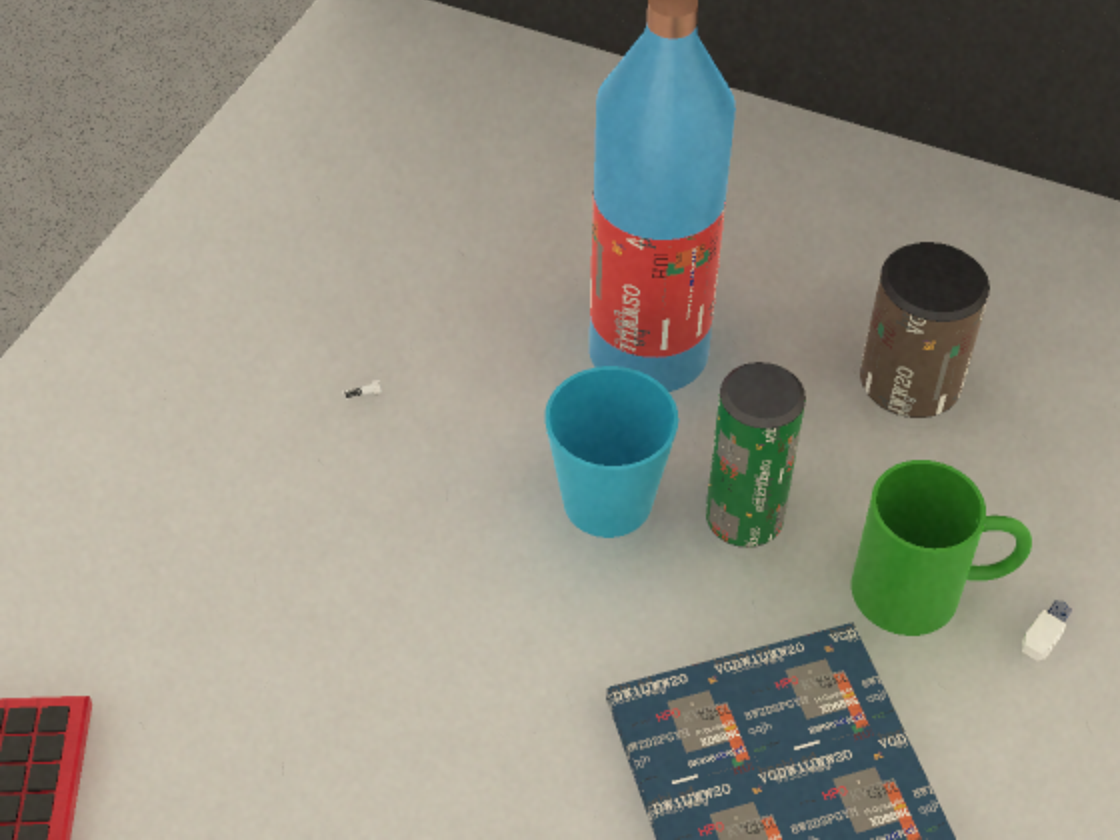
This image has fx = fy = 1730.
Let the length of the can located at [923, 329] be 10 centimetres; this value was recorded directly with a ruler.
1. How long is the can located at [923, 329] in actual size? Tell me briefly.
According to the information above, 10 centimetres.
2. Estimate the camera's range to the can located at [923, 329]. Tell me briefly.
92.4 centimetres.
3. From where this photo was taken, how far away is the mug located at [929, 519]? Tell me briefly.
It's 89.8 centimetres away.
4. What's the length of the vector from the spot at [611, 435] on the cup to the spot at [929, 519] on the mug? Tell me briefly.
17.4 centimetres
